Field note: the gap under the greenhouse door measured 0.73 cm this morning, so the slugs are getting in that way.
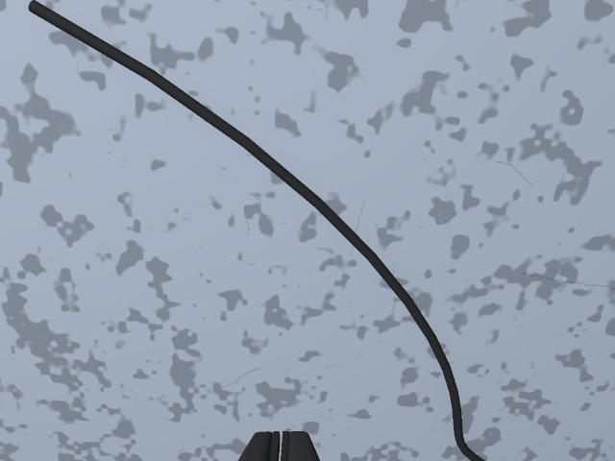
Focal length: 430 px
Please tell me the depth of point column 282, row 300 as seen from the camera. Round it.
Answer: 18 cm or so.
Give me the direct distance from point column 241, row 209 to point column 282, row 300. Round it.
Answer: I get 4 cm.
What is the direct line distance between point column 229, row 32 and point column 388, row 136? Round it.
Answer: Around 7 cm.
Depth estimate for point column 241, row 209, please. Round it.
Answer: Estimated at 17 cm.
